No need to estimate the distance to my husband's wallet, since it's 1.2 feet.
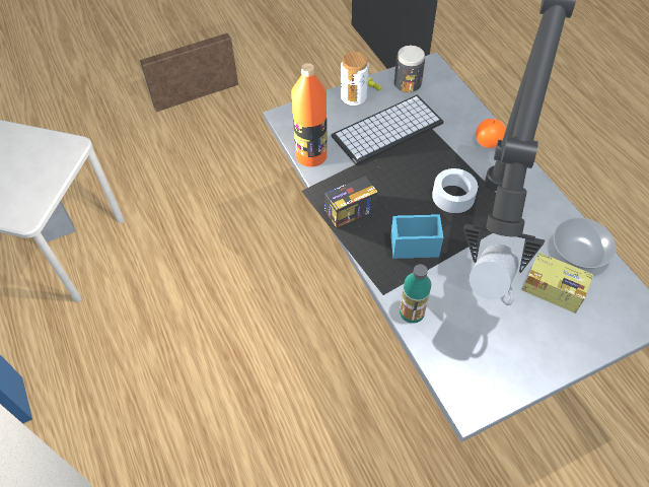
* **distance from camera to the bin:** 5.2 feet
